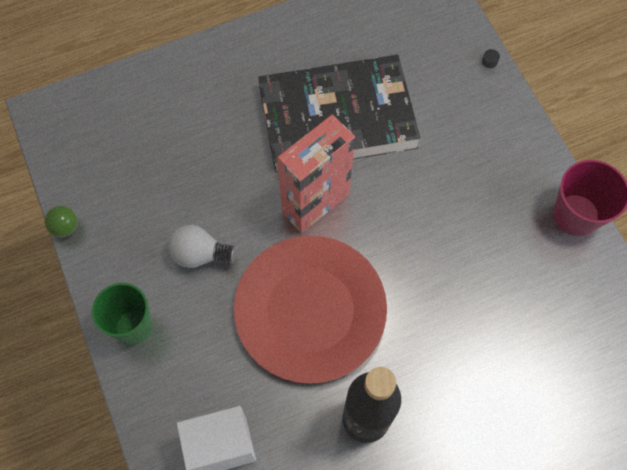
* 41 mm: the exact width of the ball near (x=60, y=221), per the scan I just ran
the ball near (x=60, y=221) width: 41 mm
